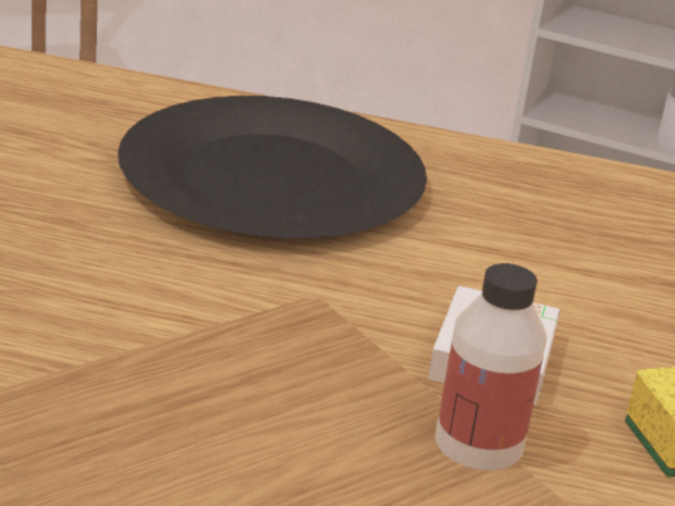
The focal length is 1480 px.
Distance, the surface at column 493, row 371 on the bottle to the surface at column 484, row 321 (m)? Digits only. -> 0.029
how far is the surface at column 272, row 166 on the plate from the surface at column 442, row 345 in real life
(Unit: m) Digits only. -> 0.294
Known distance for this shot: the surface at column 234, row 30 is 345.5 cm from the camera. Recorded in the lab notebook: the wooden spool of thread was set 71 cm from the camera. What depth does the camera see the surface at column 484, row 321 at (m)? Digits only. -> 0.841
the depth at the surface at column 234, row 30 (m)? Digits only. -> 3.455
